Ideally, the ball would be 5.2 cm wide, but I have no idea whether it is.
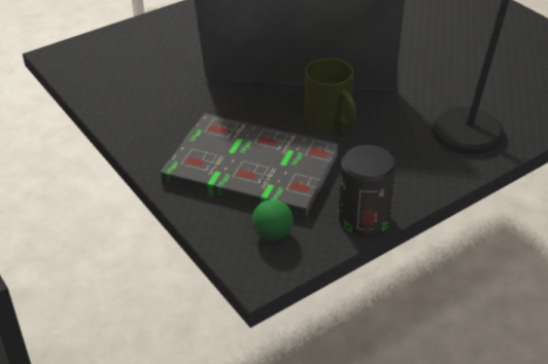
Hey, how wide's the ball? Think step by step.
Distance ≈ 114.0 cm
Opposite edges: (252, 220), (293, 220)
Size in the image = 293 − 252 = 41 px
Focal length ≈ 840 px
Physical size = distance × size in the image / focal length = 114.0 × 41 / 840 = 5.6 cm
